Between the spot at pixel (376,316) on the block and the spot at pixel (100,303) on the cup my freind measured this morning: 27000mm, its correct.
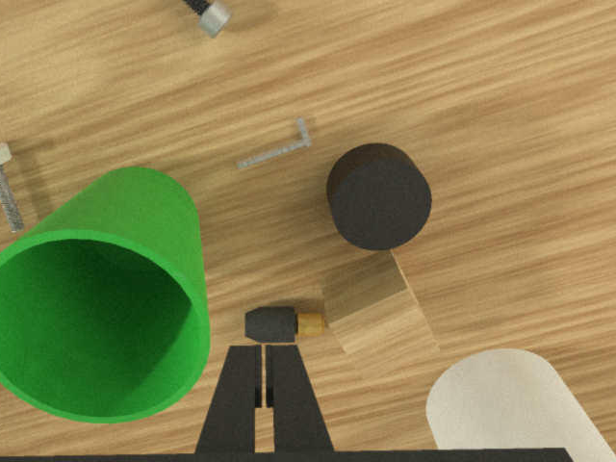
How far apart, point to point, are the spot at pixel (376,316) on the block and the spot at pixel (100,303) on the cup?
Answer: About 114mm, going by the photo. Is 27000mm a typo?
